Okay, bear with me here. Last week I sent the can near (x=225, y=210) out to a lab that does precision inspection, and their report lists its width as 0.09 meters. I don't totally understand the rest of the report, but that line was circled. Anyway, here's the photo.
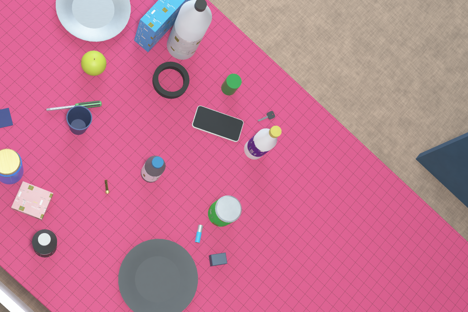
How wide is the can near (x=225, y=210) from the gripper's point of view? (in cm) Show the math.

Real size = 9.0 cm, as given
There's nothing to calculate: the width is 9.0 cm.
